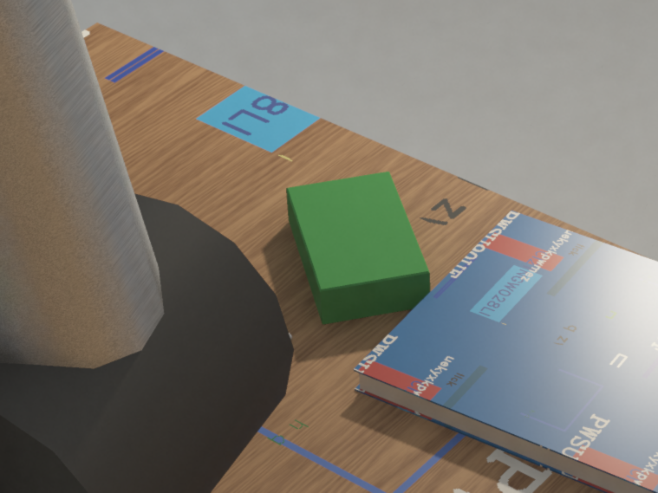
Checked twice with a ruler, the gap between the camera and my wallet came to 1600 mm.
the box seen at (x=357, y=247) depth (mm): 1100
